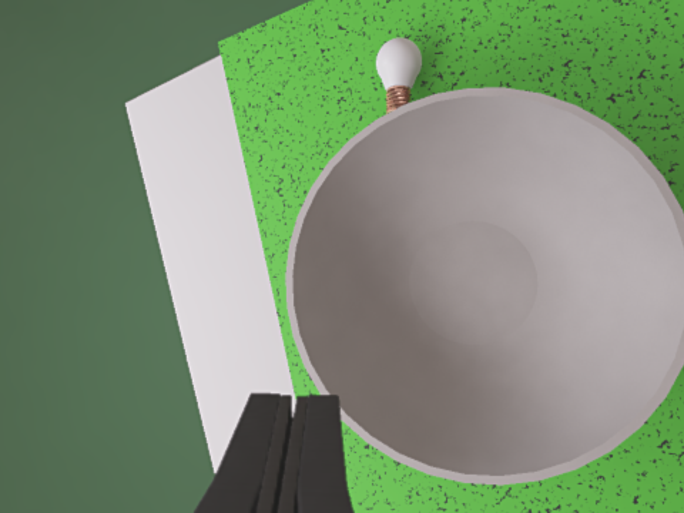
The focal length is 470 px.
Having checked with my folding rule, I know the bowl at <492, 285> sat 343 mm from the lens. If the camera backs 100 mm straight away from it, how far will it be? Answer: 443 mm
